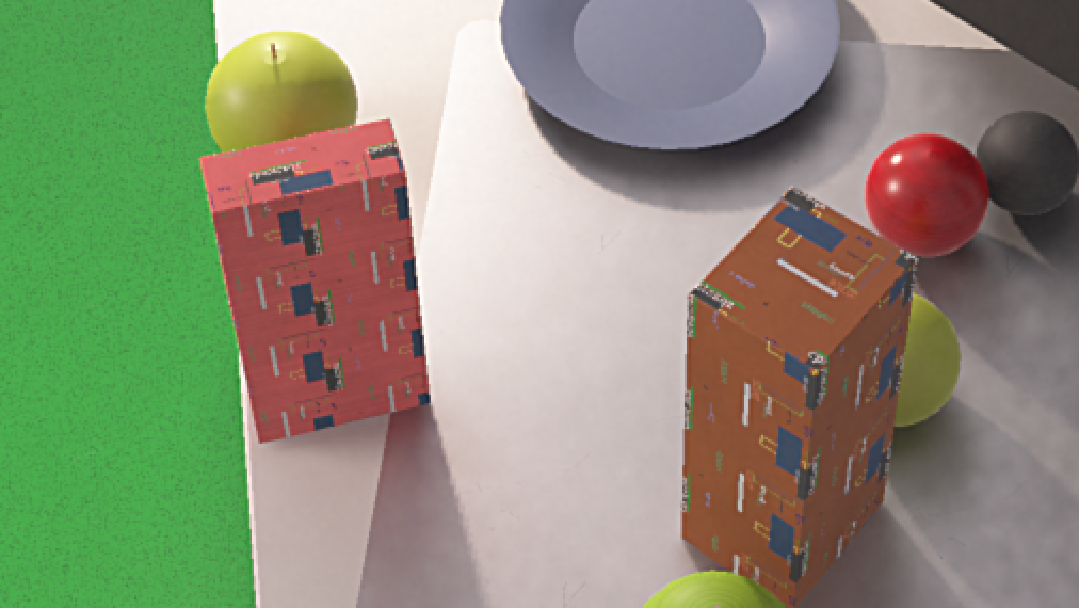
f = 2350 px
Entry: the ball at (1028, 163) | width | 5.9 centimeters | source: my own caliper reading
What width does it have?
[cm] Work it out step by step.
Physical span ≈ 5.9 cm, as given
Answer: 5.9 cm
